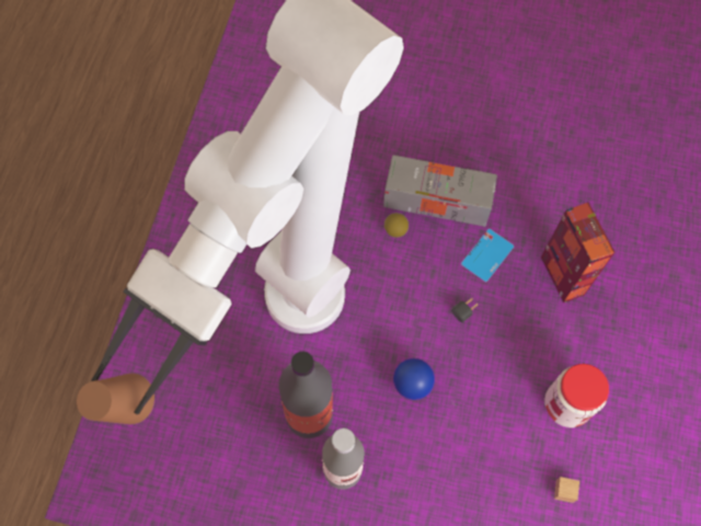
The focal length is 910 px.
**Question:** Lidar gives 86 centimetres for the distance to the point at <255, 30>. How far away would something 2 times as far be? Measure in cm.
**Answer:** 172 cm

